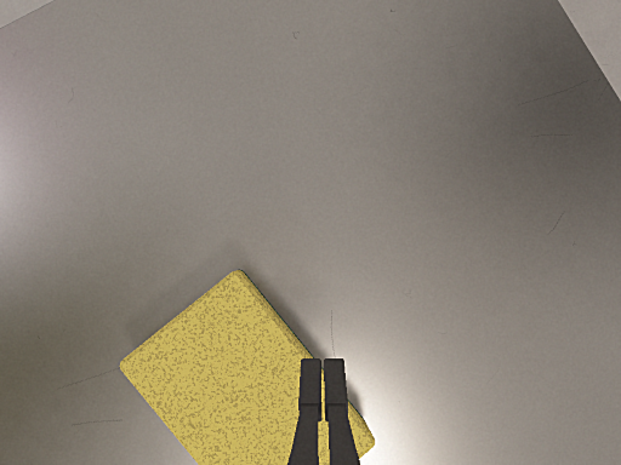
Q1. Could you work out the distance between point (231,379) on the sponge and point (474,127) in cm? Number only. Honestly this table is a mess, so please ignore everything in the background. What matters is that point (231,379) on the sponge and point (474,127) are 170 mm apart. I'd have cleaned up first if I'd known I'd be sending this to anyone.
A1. 17

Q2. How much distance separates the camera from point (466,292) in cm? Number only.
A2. 21.5

